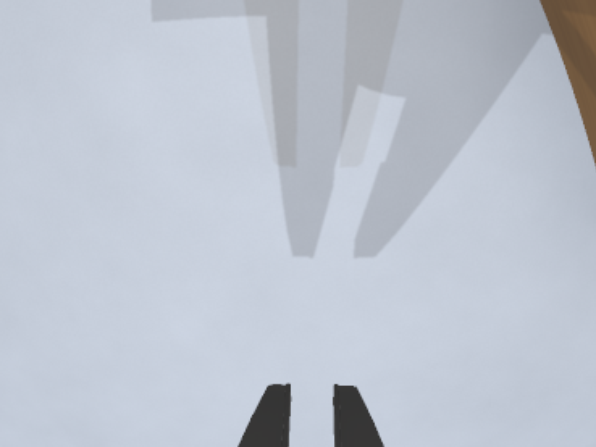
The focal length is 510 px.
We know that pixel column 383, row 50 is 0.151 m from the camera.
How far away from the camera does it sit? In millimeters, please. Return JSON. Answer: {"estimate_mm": 151}
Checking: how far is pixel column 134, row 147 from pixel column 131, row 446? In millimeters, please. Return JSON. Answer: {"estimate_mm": 165}
